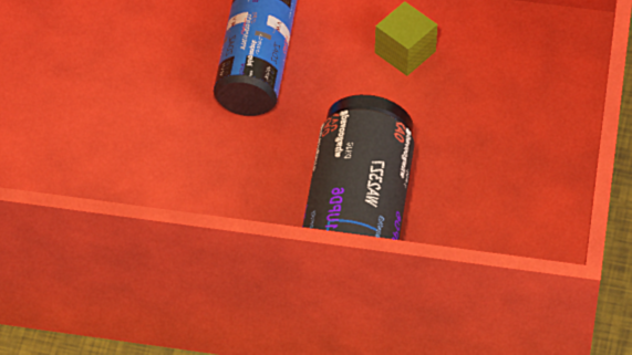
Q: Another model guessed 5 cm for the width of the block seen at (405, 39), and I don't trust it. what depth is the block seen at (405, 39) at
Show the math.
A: Physical size ≈ 5.1 cm
Edge pixels: (381, 21), (430, 56)
Size in pixels = √((430 − 381)² + (56 − 21)²) = 60 px
Focal length ≈ 3240 px
Distance from the camera = focal length × physical size ÷ size in pixels = 3240 × 5.1 ÷ 60 = 275.4 cm
